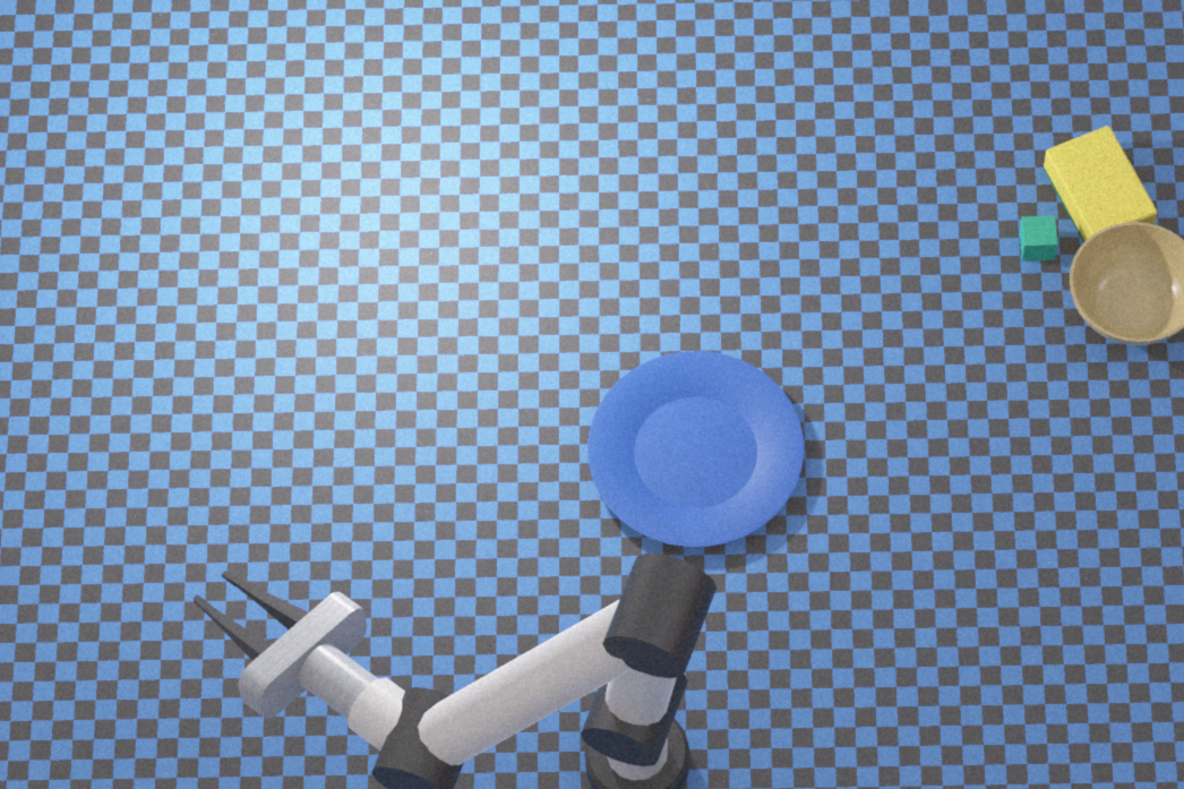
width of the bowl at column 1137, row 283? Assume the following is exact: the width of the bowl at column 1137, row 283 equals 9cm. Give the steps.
Real size ≈ 9.0 cm (from the question)
No estimate is needed, so the answer is 9.0 cm.
